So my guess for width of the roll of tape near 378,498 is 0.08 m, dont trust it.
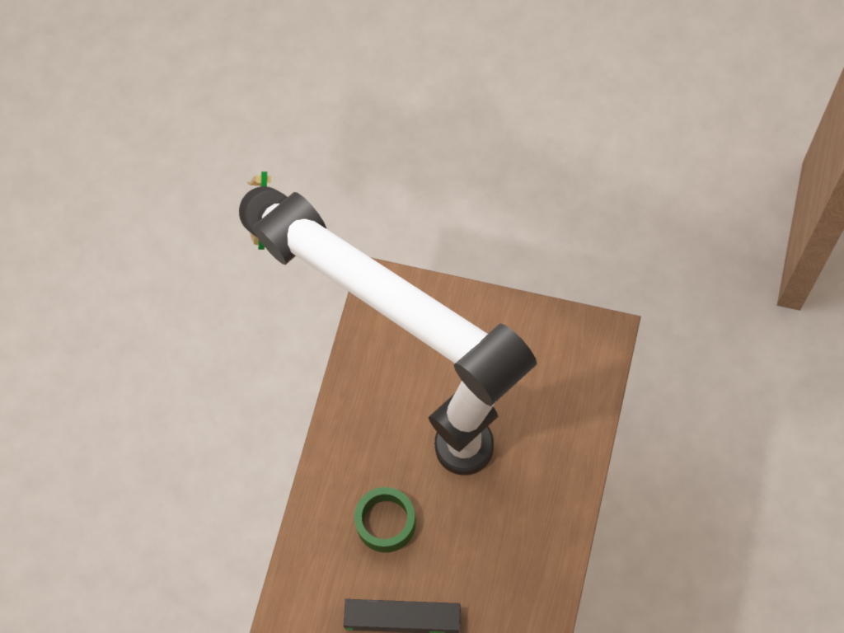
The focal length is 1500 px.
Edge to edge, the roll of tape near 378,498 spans 0.1 m.
